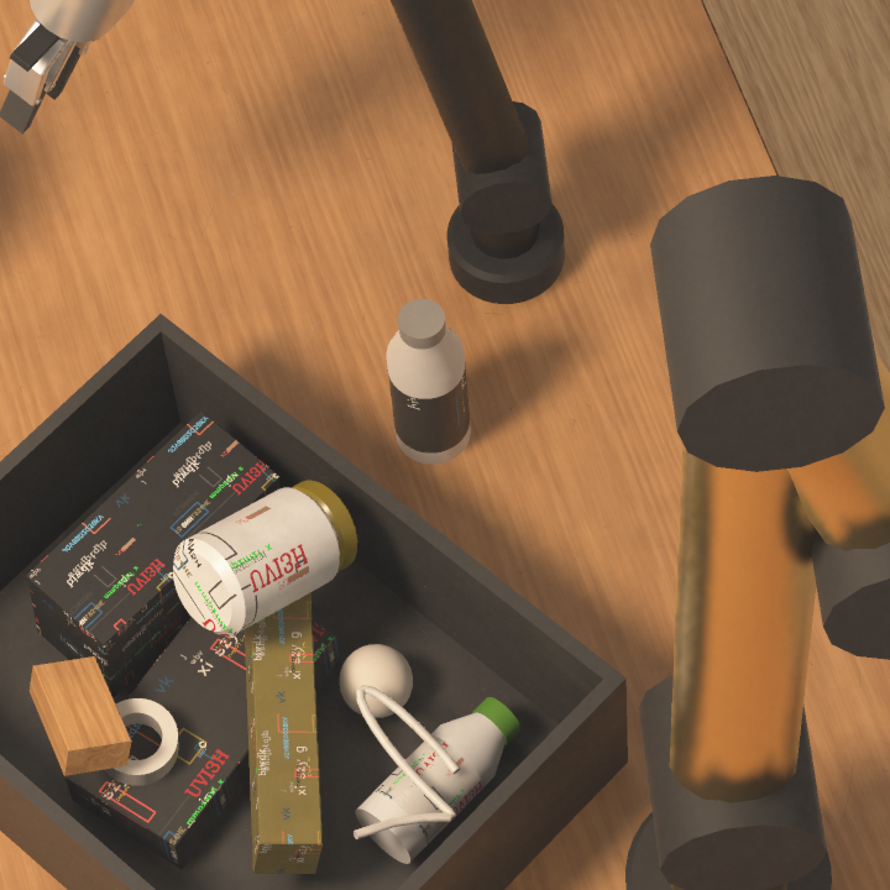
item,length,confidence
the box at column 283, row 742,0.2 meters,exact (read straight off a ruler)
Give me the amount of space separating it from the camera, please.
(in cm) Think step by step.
Physical size ≈ 20.0 cm (given)
Endpoints: (278, 611), (288, 873)
Size in pixels = √((288 − 278)² + (873 − 611)²) = 262 px
Focal length ≈ 3850 px
Distance from the camera = focal length × physical size ÷ size in pixels = 3850 × 20.0 ÷ 262 = 293.9 cm
